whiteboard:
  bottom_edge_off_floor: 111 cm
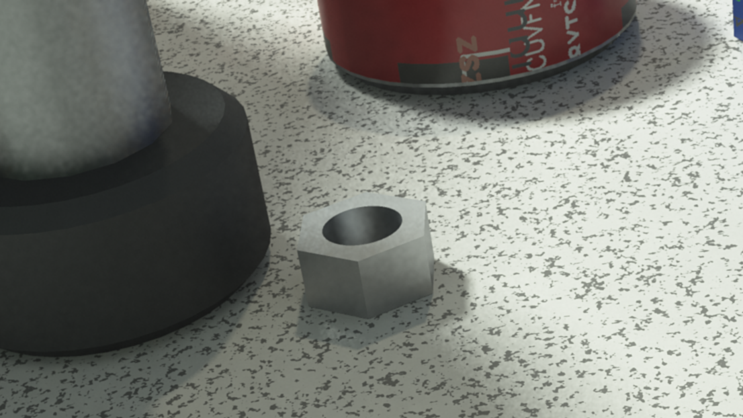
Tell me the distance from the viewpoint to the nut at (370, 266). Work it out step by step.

Physical size ≈ 2.7 cm
Edge pixels: (300, 266), (432, 245)
Size in the image = sqrt((432 - 300)^2 + (266 - 245)^2) = 134 px
Focal length ≈ 1570 px
Depth = focal length * physical size / size in the image = 1570 * 2.7 / 134 = 31.6 cm
